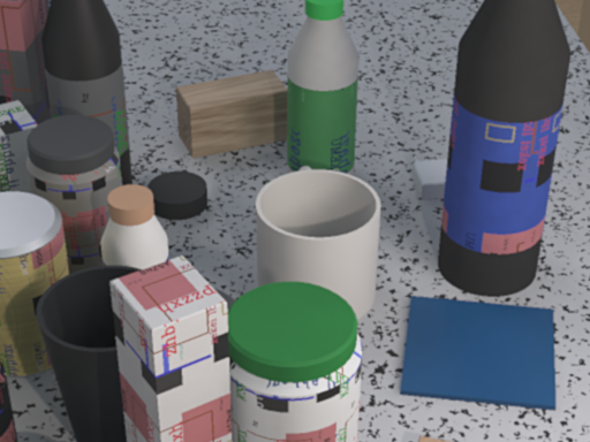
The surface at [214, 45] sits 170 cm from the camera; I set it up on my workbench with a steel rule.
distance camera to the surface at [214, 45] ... 170 cm
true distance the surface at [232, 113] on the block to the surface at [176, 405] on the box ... 62 cm
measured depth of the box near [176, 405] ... 88.8 cm
